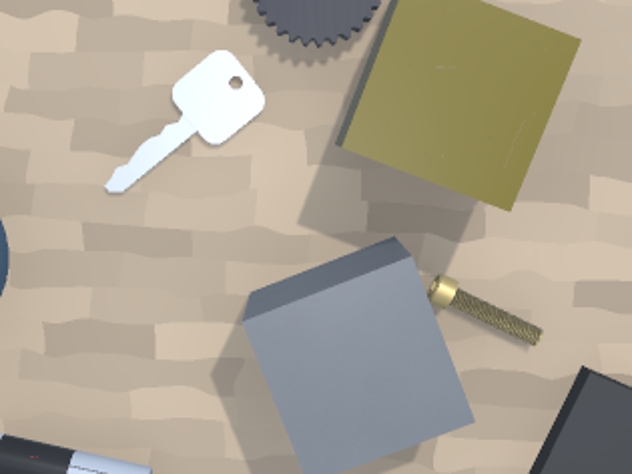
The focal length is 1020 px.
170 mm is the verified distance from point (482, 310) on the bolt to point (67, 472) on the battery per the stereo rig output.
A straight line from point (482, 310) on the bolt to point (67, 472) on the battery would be 170 mm long.
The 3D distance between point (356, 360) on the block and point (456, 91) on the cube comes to 93 mm.
